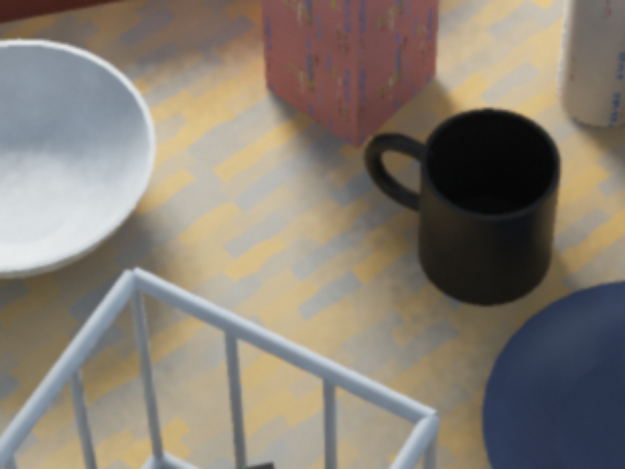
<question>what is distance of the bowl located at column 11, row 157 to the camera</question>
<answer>The bowl located at column 11, row 157 sits 1286 millimeters from the camera.</answer>
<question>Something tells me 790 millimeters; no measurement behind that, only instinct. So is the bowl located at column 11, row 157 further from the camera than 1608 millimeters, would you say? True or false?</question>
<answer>false</answer>
